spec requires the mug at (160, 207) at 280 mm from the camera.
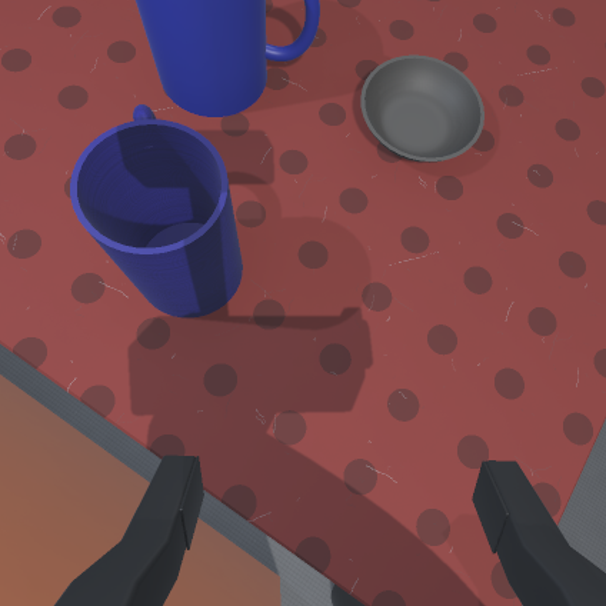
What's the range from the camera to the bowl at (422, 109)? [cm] 36 centimetres
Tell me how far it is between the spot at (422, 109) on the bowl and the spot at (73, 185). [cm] 27 centimetres
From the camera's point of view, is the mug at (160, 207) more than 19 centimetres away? yes
